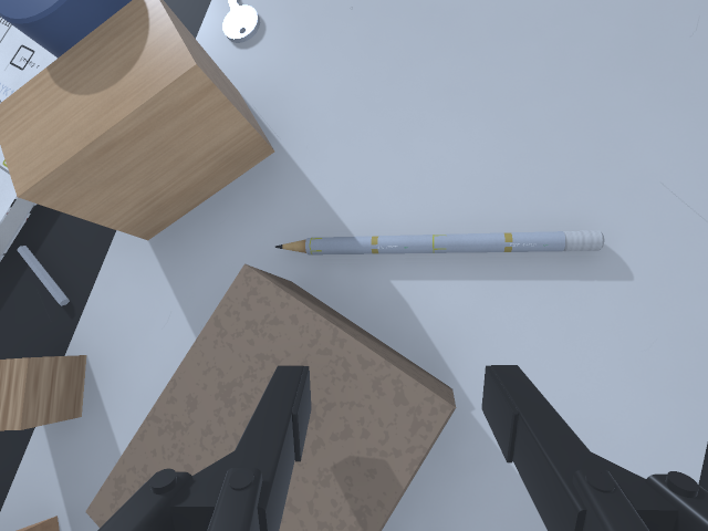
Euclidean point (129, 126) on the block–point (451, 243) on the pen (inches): 5.5
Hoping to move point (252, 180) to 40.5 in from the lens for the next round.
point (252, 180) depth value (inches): 8.1
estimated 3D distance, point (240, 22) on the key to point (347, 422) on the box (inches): 9.1
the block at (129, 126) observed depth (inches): 5.8
